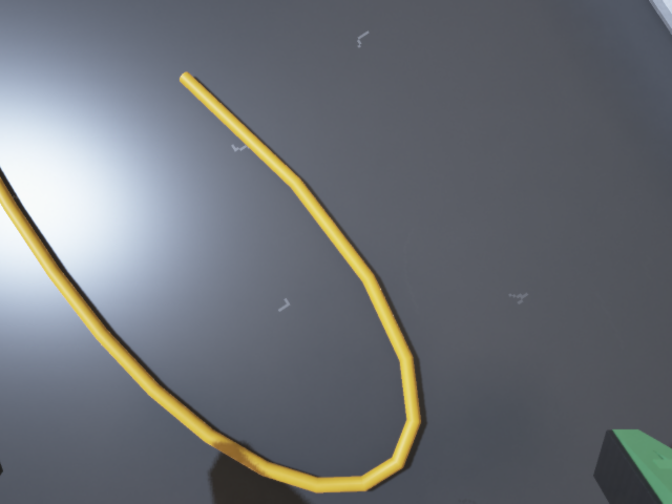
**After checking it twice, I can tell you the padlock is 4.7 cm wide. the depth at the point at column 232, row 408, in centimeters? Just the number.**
12.5

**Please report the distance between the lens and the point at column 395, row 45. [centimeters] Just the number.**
13.4

